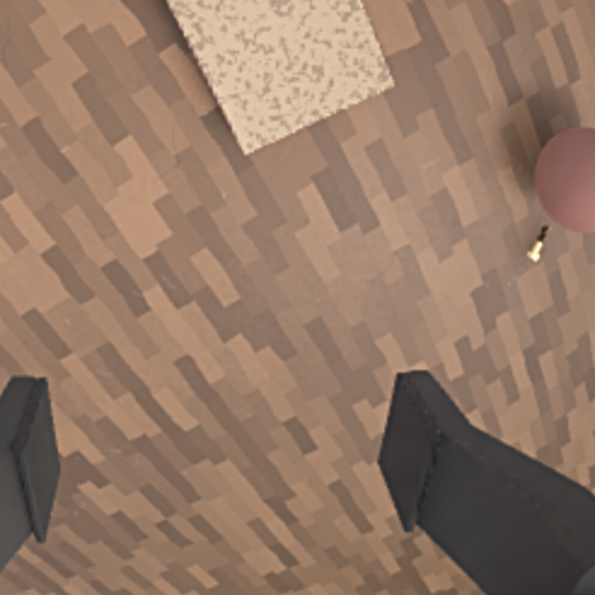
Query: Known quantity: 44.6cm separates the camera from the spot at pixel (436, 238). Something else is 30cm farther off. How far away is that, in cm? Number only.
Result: 74.6
